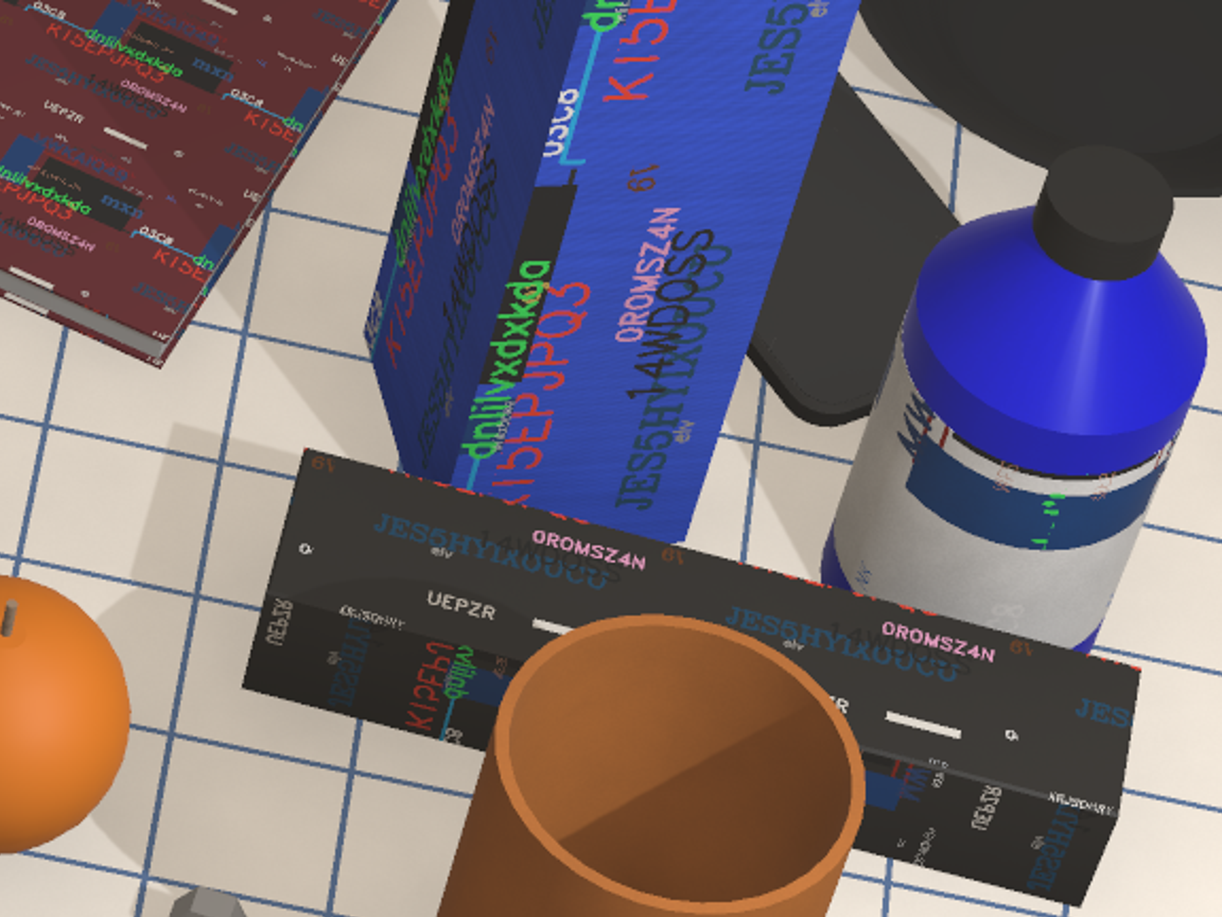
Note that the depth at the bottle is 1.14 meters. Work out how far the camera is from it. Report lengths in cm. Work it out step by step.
Distance from the camera ≈ 114.0 cm (your figure)
No estimate is needed, so the answer is 114.0 cm.
